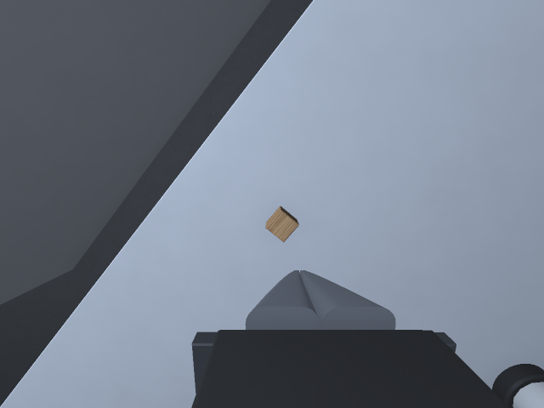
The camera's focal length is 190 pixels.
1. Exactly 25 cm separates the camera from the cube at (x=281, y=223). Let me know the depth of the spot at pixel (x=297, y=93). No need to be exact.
25 cm
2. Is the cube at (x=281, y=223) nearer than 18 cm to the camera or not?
no
